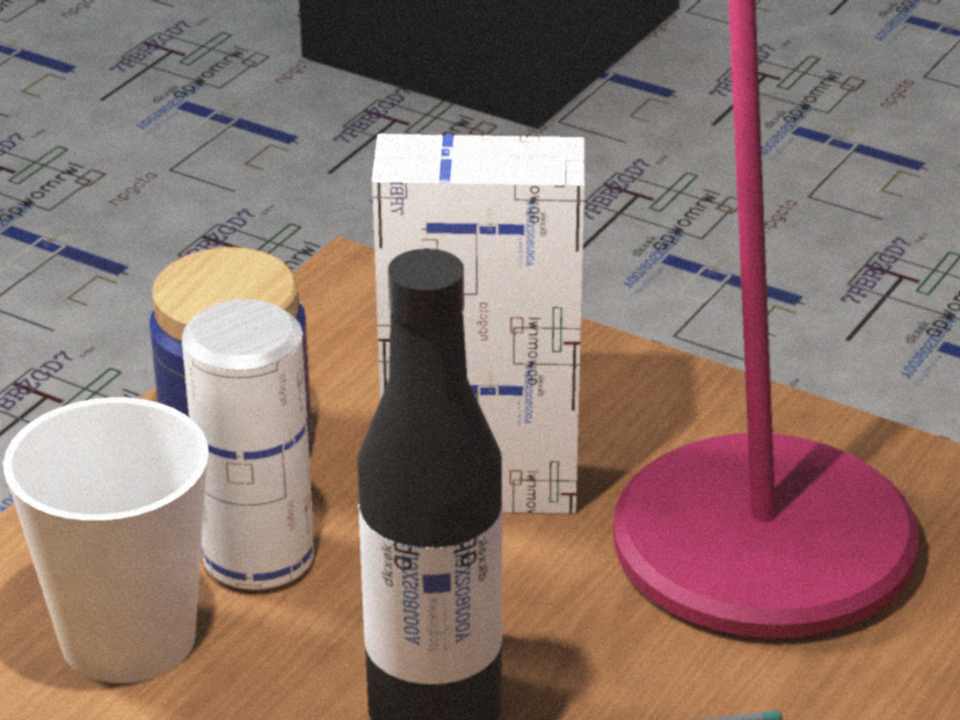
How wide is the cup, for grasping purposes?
76 mm
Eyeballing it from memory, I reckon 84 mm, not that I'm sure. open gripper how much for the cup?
76 mm
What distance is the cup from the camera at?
1100 mm
